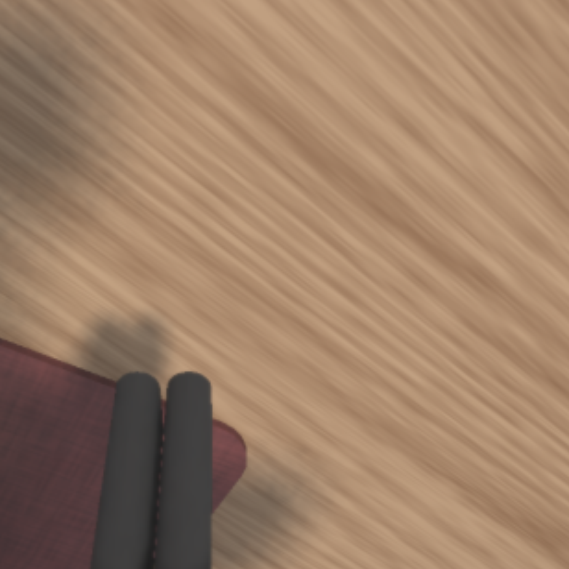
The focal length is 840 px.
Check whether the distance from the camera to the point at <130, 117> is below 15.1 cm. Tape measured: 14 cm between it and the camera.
yep
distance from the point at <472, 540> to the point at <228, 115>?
about 12.4 cm
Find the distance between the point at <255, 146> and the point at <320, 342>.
about 4.5 cm
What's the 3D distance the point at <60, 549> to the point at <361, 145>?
about 12.4 cm
